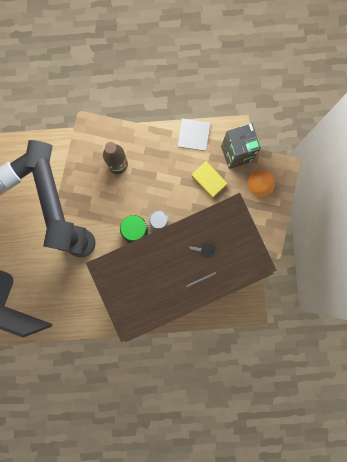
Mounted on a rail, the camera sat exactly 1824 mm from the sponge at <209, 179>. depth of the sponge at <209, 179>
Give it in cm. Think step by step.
Depth ≈ 182.4 cm (your figure)
So the depth is 182.4 cm.
